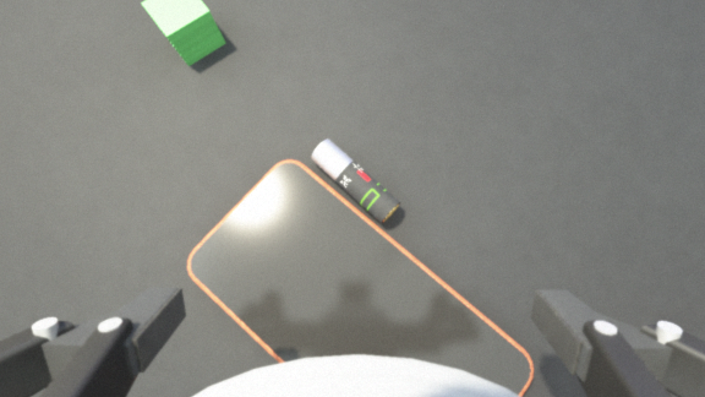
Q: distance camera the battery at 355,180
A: approx. 18.2 centimetres
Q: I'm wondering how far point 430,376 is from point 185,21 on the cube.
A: approx. 21.2 centimetres
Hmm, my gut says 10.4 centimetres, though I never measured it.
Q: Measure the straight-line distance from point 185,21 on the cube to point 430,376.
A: approx. 21.2 centimetres
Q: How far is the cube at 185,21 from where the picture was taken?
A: approx. 19.3 centimetres
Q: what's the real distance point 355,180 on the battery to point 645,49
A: approx. 19.5 centimetres
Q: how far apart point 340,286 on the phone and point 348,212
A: approx. 3.6 centimetres
